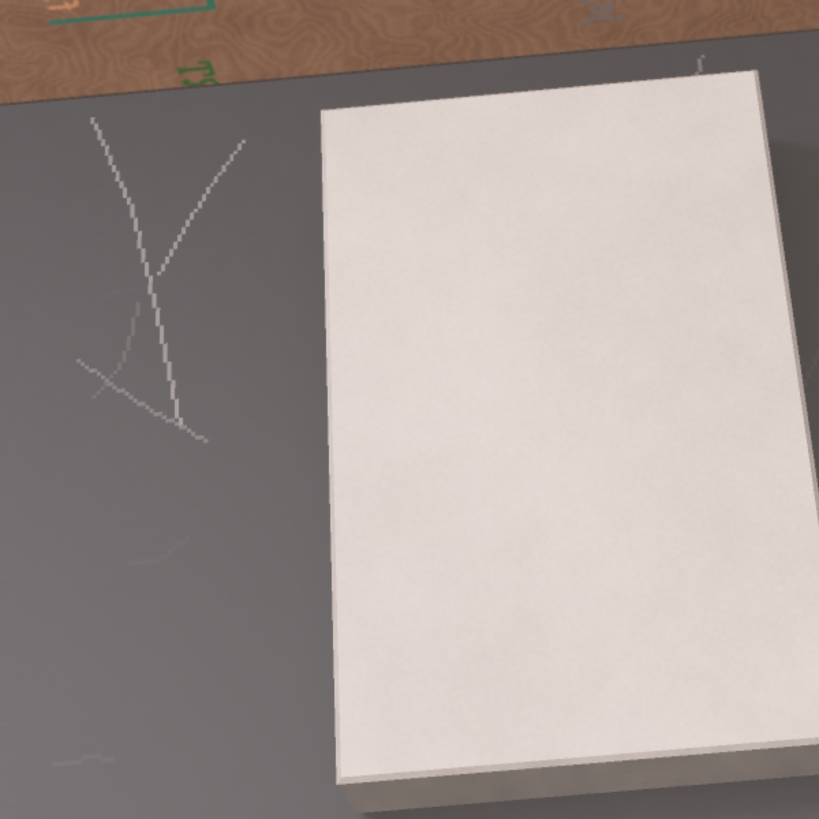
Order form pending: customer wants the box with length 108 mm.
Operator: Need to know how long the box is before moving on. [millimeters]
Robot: Looks like 115 mm.
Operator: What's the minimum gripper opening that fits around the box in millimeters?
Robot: Roughly 73 mm.
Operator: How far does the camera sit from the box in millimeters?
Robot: Approximately 273 mm.
